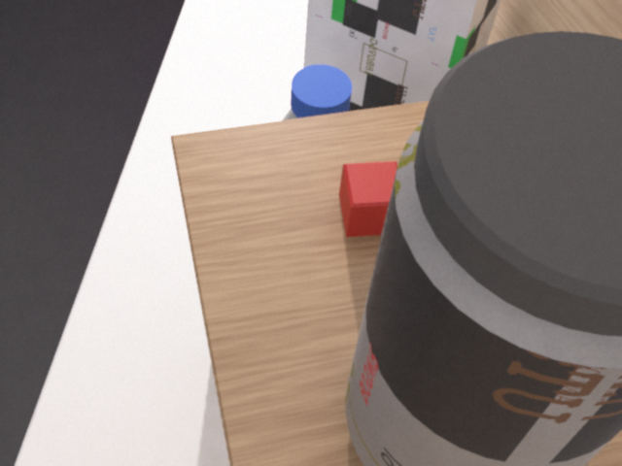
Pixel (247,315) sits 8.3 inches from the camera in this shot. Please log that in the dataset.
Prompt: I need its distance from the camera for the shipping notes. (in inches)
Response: 8.3

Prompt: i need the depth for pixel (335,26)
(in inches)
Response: 12.5

